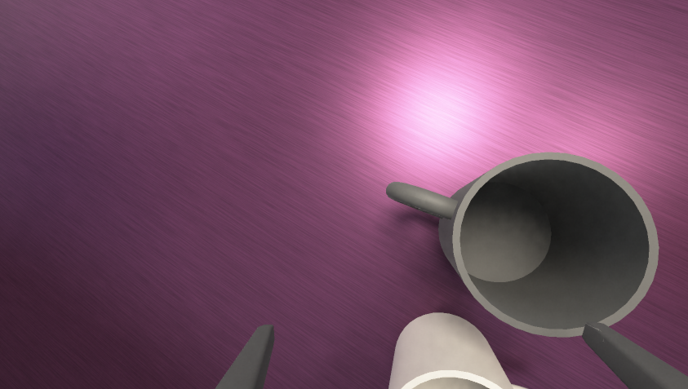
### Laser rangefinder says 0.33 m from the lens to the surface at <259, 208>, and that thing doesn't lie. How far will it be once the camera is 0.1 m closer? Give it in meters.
That comes to 0.23 m.

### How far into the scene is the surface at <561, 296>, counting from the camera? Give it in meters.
0.198 m.

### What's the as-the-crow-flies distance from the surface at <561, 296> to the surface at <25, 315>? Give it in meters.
It comes to 0.571 m.

